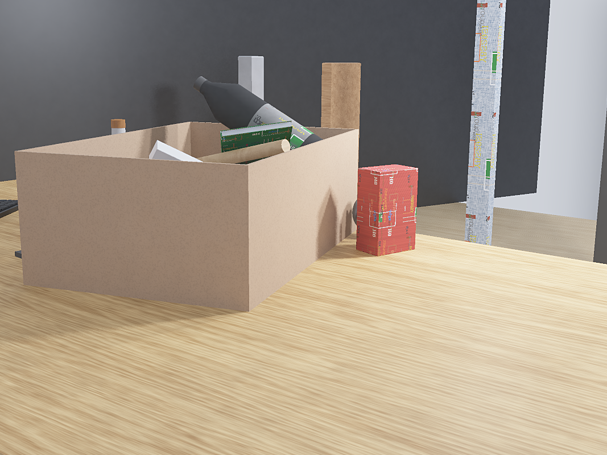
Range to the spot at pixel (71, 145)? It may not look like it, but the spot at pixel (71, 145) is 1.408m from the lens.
The stated value is 1.408m.
